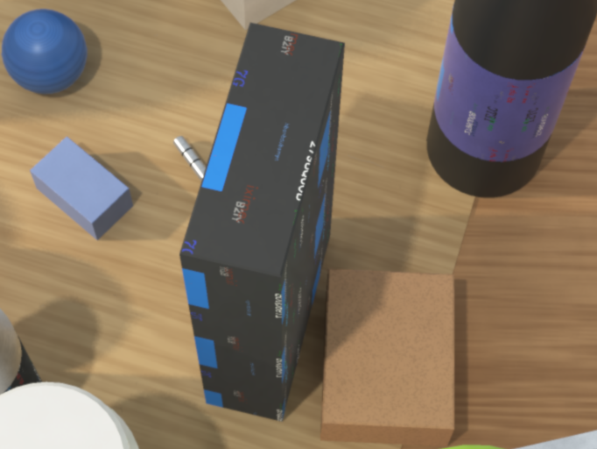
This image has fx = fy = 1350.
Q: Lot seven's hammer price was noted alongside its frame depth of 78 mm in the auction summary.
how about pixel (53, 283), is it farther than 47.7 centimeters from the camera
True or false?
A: True.
